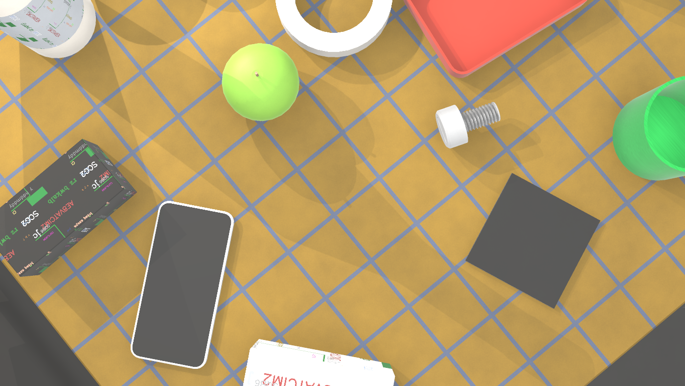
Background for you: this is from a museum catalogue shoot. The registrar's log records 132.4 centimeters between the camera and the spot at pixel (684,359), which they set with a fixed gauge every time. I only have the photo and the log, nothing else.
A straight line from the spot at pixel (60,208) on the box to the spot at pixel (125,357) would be 14 centimeters long.
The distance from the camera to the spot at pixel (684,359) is 132.4 centimeters.
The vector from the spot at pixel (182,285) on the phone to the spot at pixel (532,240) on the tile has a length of 30.1 centimeters.
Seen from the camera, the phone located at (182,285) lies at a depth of 73.5 centimeters.
